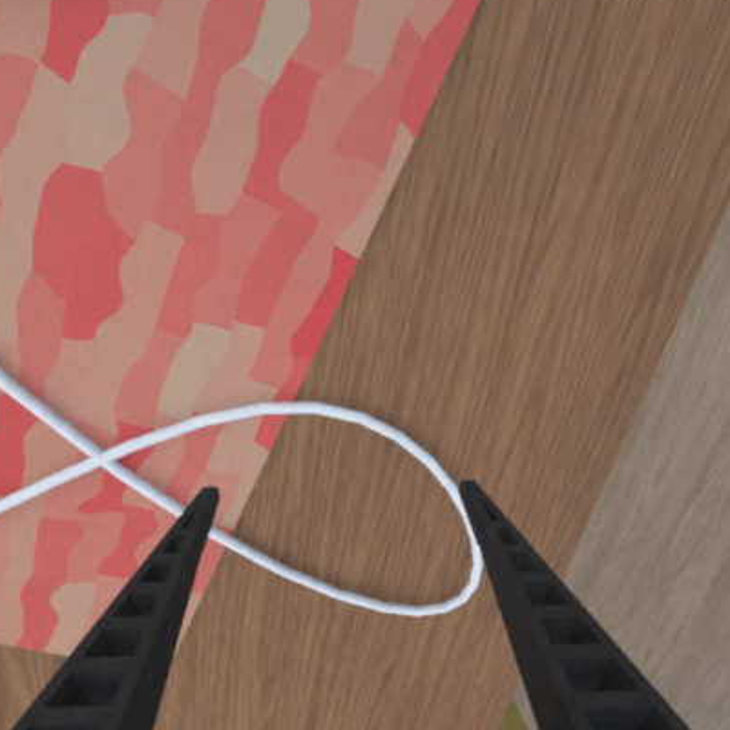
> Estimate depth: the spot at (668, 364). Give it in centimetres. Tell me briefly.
Maybe 124.8 cm.
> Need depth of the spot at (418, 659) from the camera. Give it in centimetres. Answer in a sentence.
I'd say 29.3 cm.
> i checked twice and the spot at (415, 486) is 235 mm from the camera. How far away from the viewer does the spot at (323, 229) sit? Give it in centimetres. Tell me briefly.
18.3 cm from the camera.
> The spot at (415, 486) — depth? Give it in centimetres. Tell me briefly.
23.5 cm from the camera.
